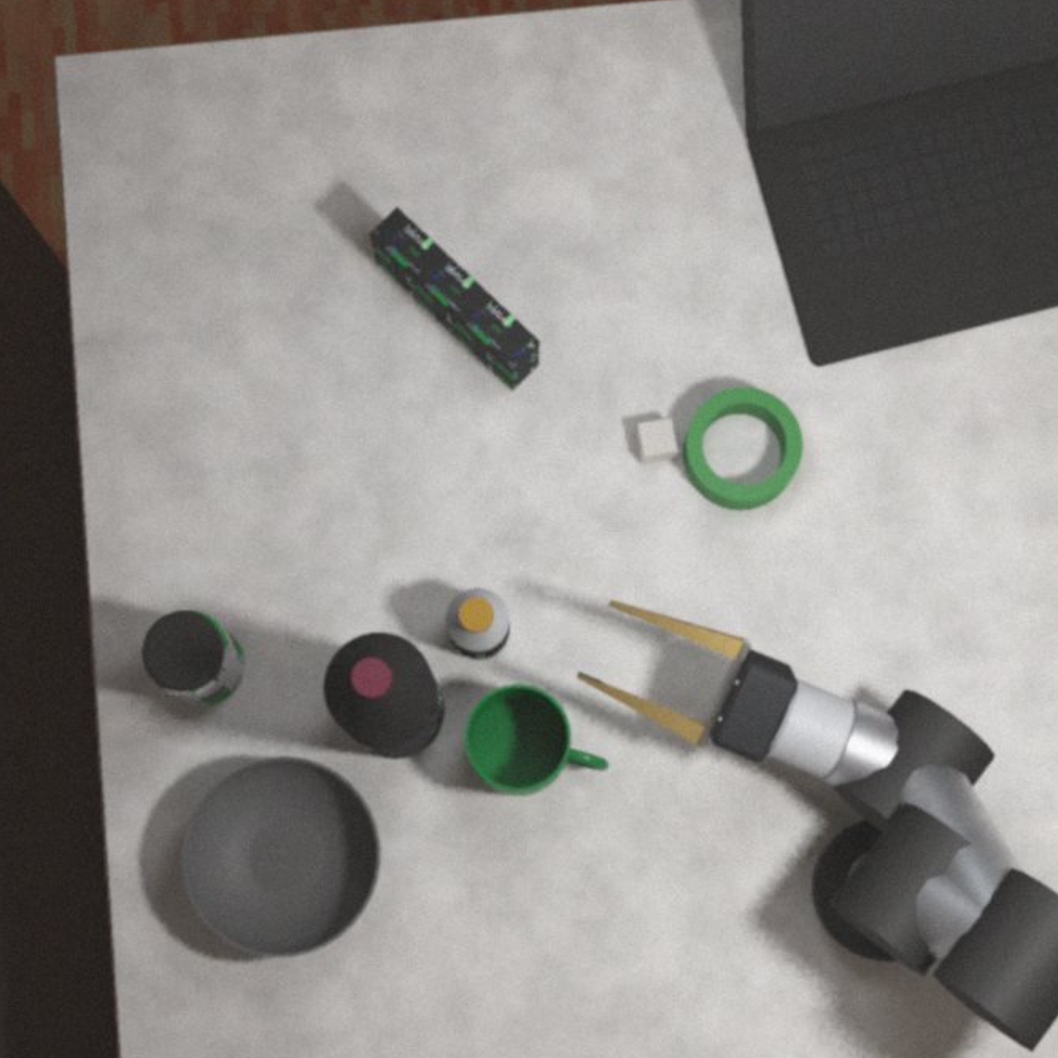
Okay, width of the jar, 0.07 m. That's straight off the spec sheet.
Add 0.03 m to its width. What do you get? 0.1 m
